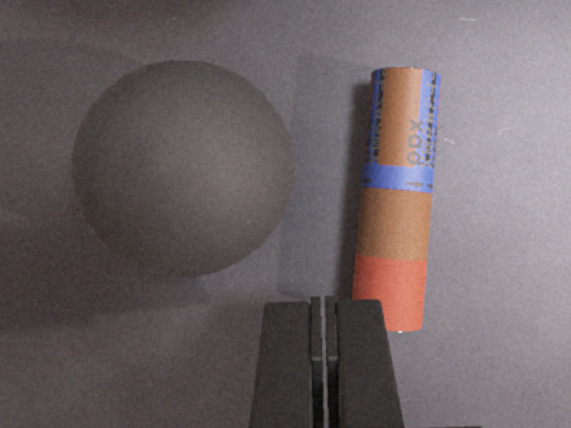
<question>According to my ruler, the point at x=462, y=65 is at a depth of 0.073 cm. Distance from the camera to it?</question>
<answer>It looks closer to 15.2 cm, so I'd double-check that 0.073 cm.</answer>
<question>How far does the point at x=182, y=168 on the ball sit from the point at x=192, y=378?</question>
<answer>approx 7.5 cm</answer>
